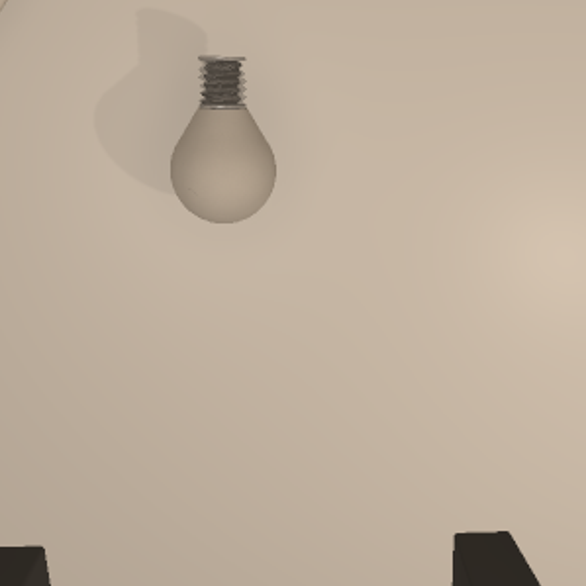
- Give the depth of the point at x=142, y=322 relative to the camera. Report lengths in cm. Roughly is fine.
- 43 cm
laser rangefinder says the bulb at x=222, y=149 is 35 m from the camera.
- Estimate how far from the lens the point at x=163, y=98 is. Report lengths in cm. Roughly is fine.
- 39 cm
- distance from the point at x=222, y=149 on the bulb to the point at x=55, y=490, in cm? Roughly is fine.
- 27 cm
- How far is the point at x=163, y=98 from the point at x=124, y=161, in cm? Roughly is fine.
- 4 cm
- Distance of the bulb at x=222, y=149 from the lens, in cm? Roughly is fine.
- About 35 cm, going by the photo. Is 35 m a typo?
